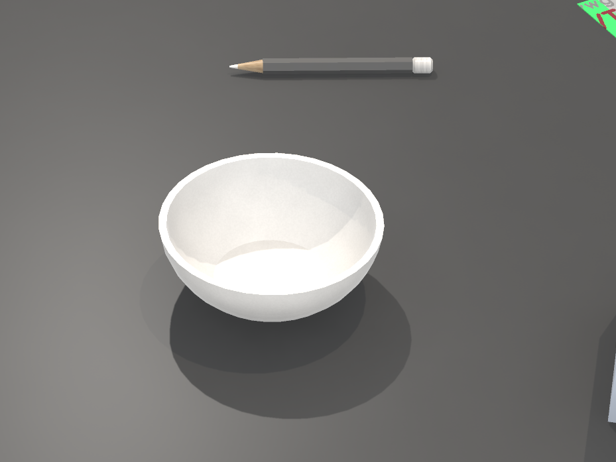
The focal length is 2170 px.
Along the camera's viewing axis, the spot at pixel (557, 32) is 39.3 inches out.
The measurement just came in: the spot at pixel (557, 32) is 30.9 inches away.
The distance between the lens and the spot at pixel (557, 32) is 30.9 inches.
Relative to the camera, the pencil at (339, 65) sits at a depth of 29.9 inches.
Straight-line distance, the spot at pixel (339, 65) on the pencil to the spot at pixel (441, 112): 1.6 inches.
